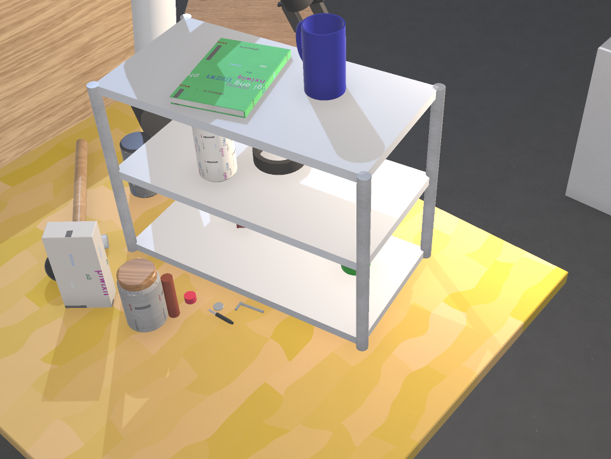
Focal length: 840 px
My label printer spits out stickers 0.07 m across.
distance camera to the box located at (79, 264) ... 1.4 m.
